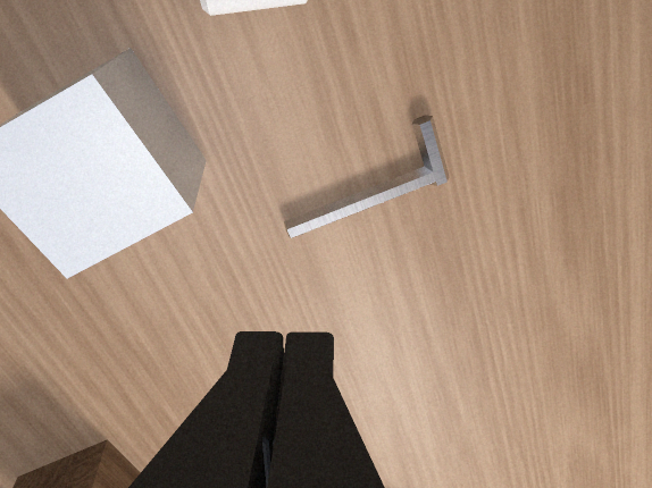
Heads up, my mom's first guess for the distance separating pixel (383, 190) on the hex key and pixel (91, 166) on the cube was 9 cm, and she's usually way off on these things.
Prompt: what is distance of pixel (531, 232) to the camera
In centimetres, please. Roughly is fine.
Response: 26 cm.

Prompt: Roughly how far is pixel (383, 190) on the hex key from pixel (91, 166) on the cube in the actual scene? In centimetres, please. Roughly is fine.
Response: 12 cm.

